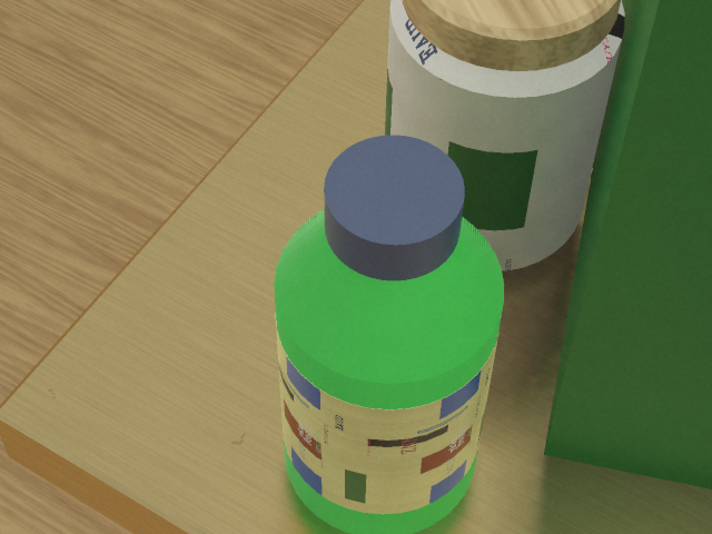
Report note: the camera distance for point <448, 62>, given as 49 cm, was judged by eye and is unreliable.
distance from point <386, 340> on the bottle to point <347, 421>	3 cm
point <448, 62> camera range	36.3 cm
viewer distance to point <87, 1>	178.8 cm
